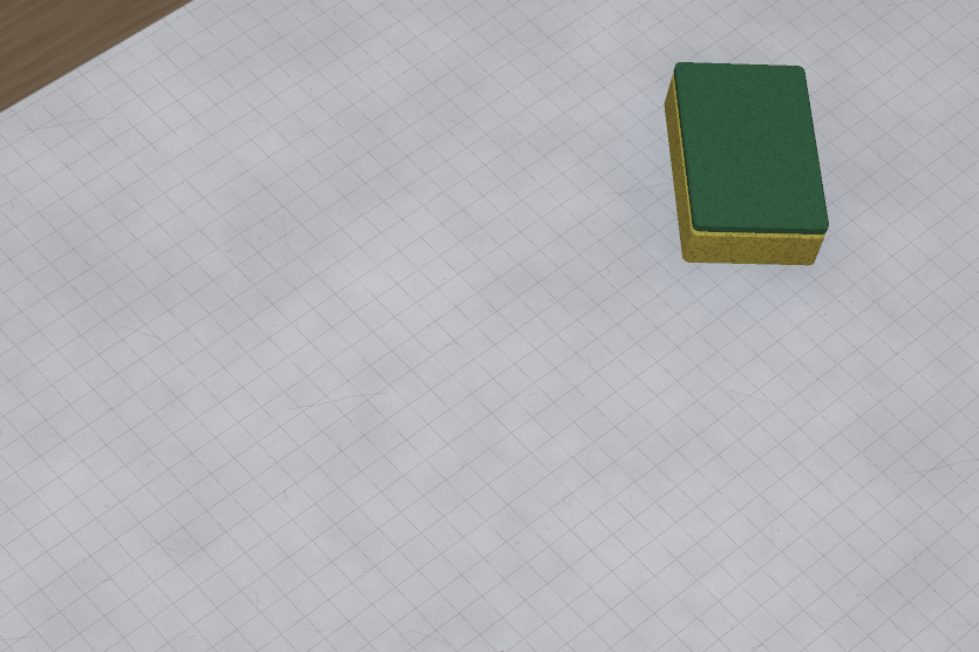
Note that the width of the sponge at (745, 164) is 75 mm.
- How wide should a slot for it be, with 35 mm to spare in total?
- It works out to 110 mm.
